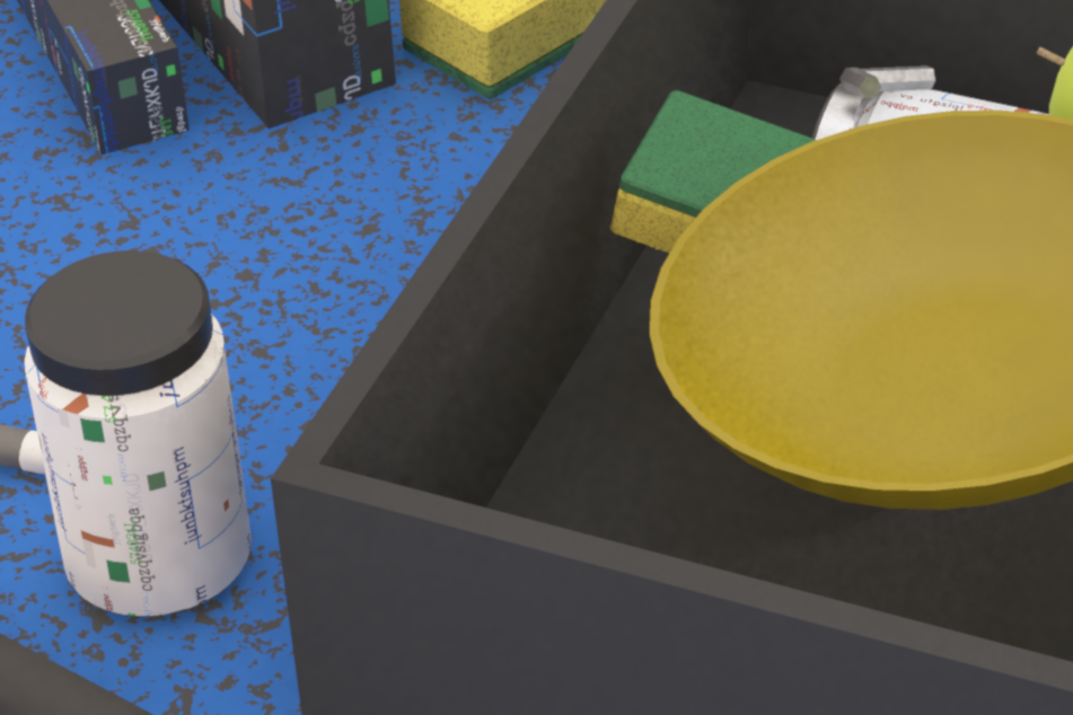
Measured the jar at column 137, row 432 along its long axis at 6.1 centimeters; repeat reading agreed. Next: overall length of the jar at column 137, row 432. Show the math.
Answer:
True span ≈ 6.1 cm, as given
So the length is 6.1 cm.
